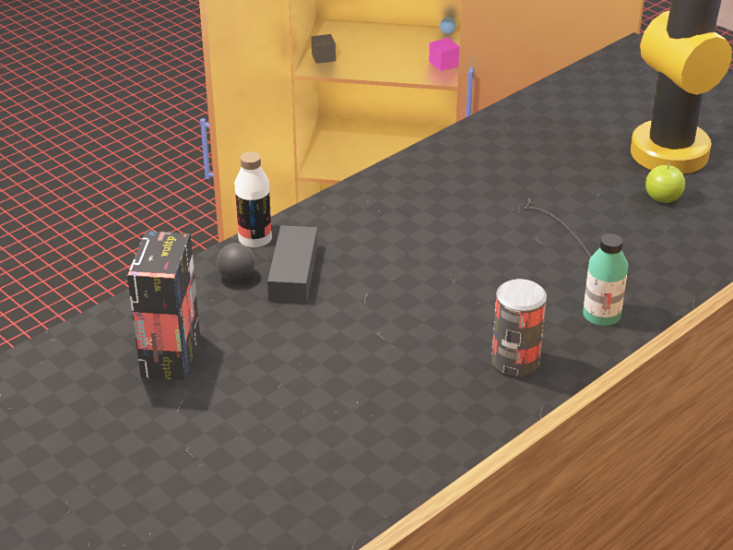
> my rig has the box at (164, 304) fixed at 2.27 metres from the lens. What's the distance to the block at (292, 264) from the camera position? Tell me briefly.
2.56 metres.
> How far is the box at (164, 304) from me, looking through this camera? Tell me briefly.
The stated value is 2.27 metres.
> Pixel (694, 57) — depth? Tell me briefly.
Depth: 2.73 metres.
